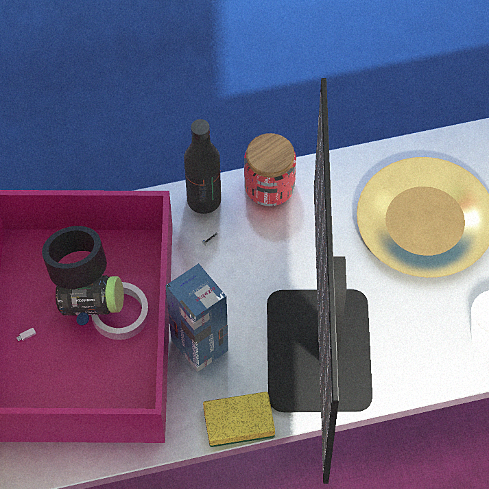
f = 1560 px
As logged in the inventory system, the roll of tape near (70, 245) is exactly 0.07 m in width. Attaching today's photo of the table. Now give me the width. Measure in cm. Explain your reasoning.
True size ~ 7.0 cm (as stated)
Answer: 7.0 cm
